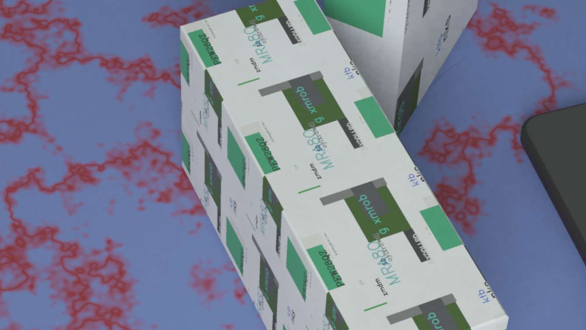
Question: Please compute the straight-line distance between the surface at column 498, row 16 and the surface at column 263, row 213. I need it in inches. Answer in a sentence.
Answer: I get 8.1 inches.

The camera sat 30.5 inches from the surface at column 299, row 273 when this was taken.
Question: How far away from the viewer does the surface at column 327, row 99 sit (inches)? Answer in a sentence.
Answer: It's 31.8 inches away.

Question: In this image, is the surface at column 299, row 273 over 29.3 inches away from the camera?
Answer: Yes

